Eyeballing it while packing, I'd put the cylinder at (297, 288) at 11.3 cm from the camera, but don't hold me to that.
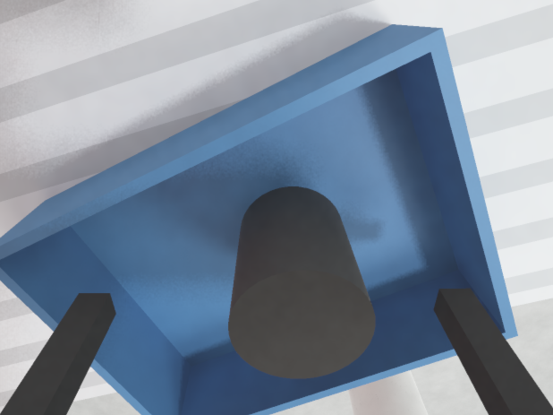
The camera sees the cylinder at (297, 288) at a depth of 10.3 cm.
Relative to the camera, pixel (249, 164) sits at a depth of 14.3 cm.
